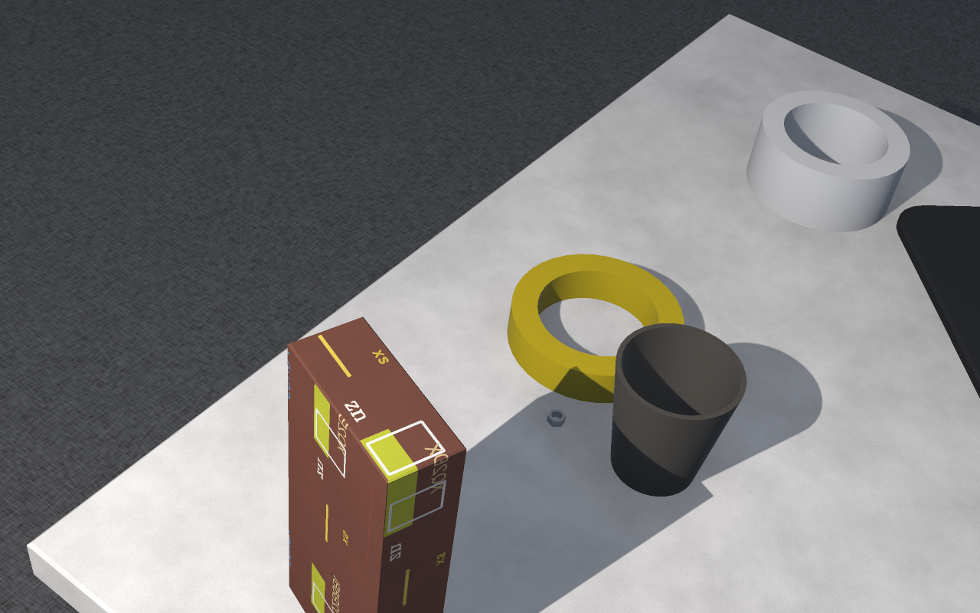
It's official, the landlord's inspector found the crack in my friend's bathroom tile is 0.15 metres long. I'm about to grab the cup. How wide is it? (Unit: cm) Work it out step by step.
Distance from the camera ≈ 67.2 cm
Opposite edges: (615, 377), (717, 438)
Apparent span = sqrt((717 - 615)^2 + (438 - 377)^2) = 119 px
Focal length ≈ 1260 px
True span = distance from the camera * apparent span / focal length = 67.2 * 119 / 1260 = 6.3 cm
